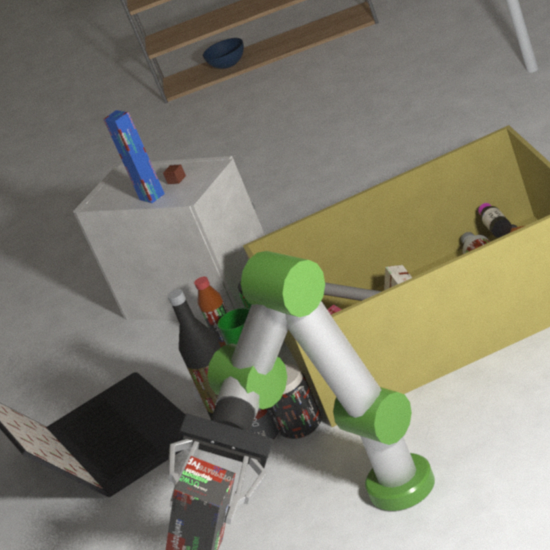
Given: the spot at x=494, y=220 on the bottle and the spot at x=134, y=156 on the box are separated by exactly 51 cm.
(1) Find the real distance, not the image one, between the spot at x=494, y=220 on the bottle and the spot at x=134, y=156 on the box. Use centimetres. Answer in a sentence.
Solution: It comes to 51 centimeters.
